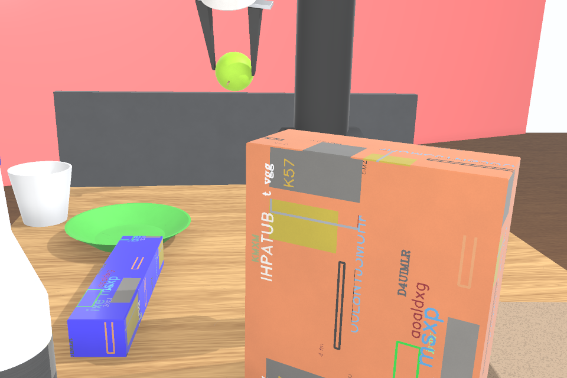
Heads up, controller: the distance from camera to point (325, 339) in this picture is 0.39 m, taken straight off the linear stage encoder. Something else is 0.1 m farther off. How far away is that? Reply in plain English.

That would be 0.49 m.

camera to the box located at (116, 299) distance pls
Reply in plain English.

The camera sees the box located at (116, 299) at a depth of 0.511 m.

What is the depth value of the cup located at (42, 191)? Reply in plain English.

Along the camera's viewing axis, the cup located at (42, 191) is 0.765 m out.

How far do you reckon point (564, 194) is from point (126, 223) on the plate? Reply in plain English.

Going straight from point (126, 223) on the plate to point (564, 194) covers 3.413 m.

